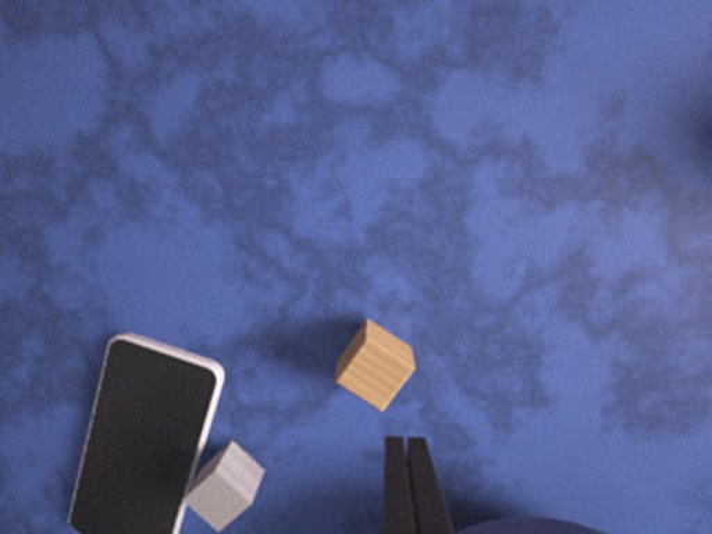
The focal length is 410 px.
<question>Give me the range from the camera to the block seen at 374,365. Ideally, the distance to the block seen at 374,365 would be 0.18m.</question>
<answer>It's roughly 0.22m from the lens.</answer>
